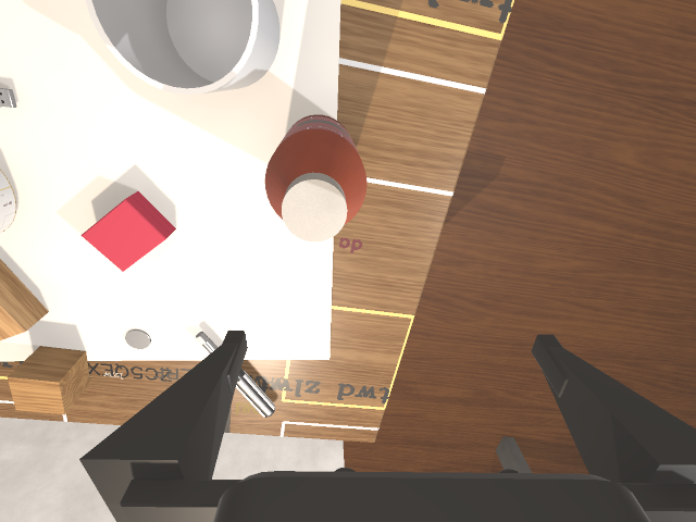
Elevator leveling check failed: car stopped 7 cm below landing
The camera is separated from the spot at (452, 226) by 100 cm.
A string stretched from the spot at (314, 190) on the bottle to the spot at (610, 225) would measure 116 cm.
